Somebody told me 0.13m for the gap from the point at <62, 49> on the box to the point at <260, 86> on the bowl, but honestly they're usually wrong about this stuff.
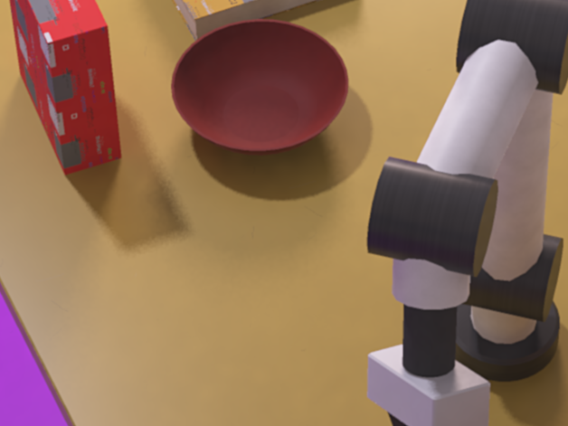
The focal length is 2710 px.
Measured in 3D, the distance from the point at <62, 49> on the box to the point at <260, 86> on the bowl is 0.29m.
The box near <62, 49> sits 2.69m from the camera.
